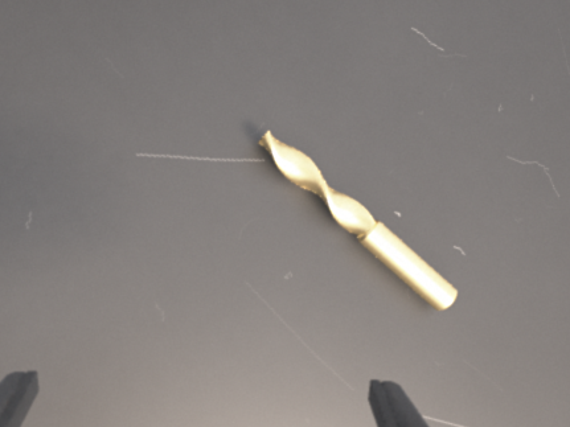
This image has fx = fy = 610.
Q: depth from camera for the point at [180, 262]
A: 18.2 cm
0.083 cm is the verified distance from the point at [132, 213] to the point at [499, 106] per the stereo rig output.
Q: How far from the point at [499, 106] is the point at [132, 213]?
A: About 15.1 cm, going by the photo. Is 0.083 cm a typo?
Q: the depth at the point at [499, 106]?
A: 24.8 cm
